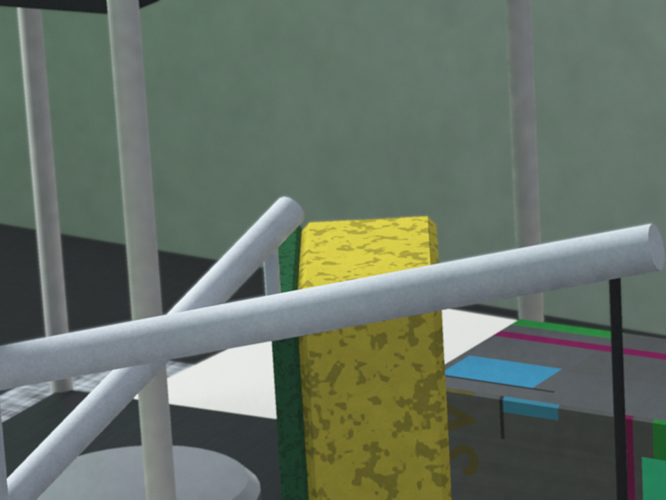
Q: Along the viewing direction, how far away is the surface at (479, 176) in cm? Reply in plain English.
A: The surface at (479, 176) is at a depth of 408 centimeters.
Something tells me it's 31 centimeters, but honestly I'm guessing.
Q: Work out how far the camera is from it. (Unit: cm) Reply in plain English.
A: The range from the camera to the surface at (479, 176) is 408 centimeters.
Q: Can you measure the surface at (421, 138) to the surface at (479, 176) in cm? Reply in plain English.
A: The surface at (421, 138) and the surface at (479, 176) are 9.3 centimeters apart.
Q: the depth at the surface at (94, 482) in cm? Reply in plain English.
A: The surface at (94, 482) is at a depth of 115.6 centimeters.
